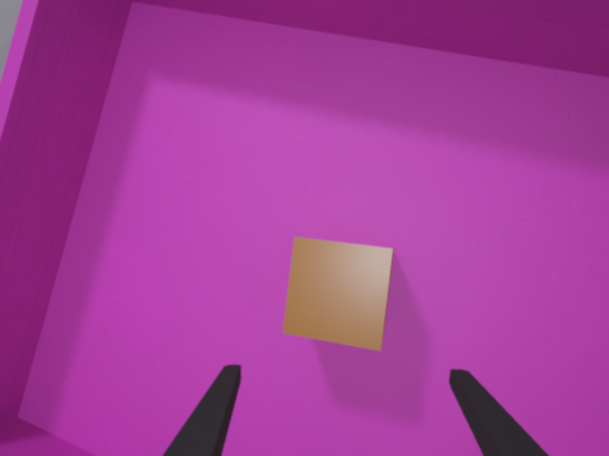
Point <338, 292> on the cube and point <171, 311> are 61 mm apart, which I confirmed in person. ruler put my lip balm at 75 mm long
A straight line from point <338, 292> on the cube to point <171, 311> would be 61 mm long.
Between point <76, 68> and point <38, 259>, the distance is 61 mm.
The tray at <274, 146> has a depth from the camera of 119 mm.
